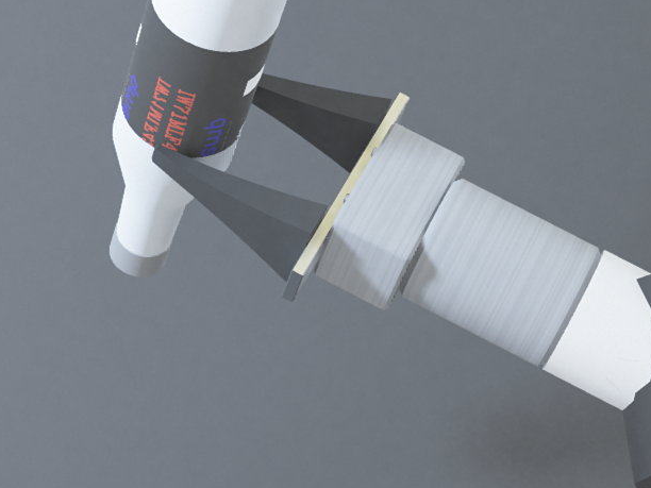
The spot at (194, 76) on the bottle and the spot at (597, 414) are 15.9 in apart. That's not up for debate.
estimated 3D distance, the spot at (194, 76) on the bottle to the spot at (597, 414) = 15.9 in
